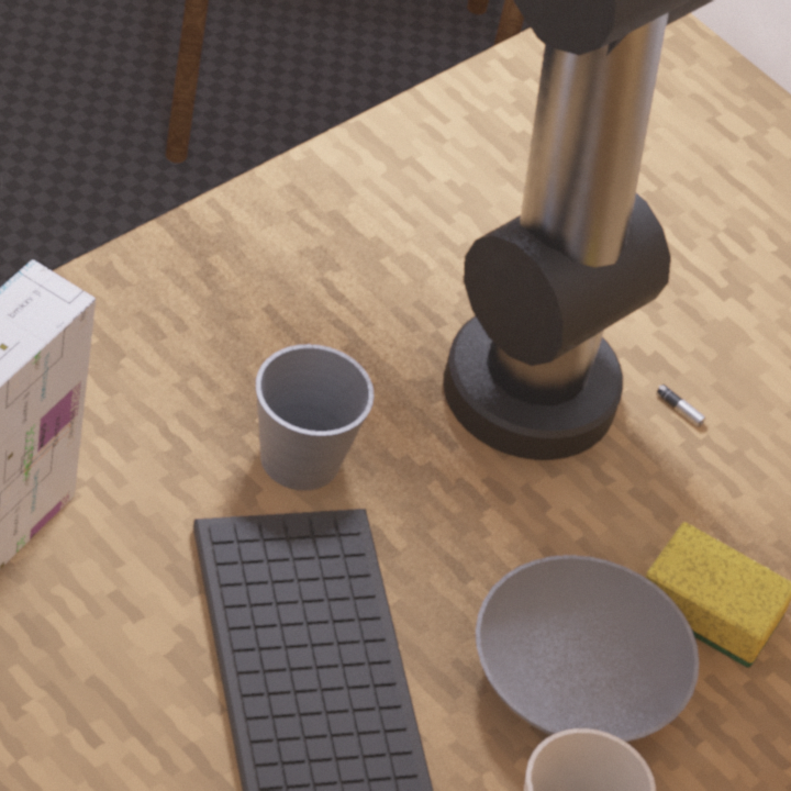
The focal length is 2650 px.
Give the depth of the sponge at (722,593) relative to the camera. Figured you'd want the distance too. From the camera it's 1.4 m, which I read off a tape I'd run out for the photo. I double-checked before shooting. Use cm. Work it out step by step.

Distance from the camera ≈ 140.0 cm (your figure)
So the depth is 140.0 cm.
